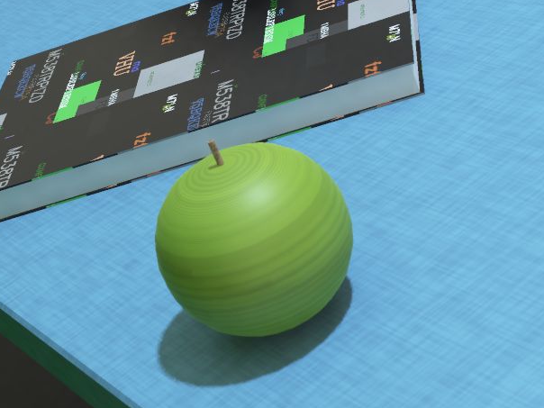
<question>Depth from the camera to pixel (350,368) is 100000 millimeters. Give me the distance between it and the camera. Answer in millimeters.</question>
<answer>It looks closer to 494 millimeters, so I'd double-check that 100000 millimeters.</answer>
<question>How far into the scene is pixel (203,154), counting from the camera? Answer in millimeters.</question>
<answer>671 millimeters.</answer>
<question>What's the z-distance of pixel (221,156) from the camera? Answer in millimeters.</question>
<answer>506 millimeters.</answer>
